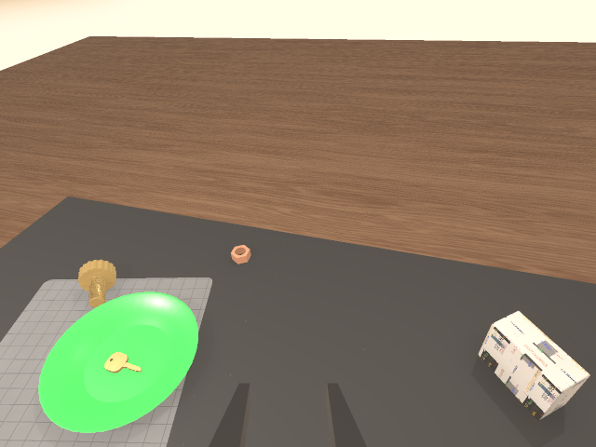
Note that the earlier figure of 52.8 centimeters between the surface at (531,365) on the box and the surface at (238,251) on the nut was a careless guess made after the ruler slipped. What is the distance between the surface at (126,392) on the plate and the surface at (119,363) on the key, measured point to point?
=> about 3.9 centimeters
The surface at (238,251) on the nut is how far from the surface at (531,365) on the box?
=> about 39.9 centimeters
